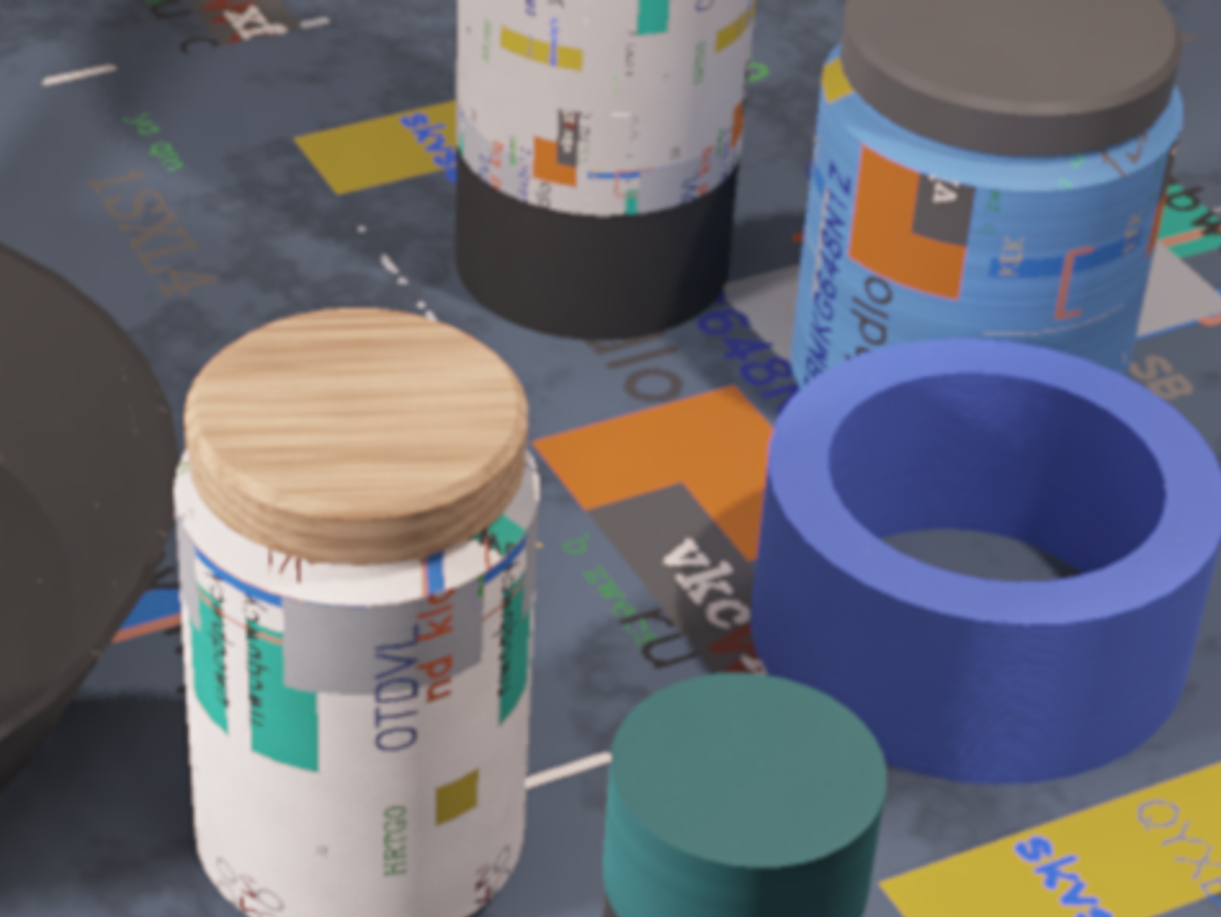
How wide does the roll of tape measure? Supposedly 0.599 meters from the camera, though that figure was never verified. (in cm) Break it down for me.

Distance ≈ 63.6 cm
Edge pixels: (763, 517), (1205, 606)
Apparent size = √((1205 − 763)² + (606 − 517)²) = 451 px
Focal length ≈ 2860 px
Physical size = distance × apparent size ÷ focal length = 63.6 × 451 ÷ 2860 = 10.0 cm
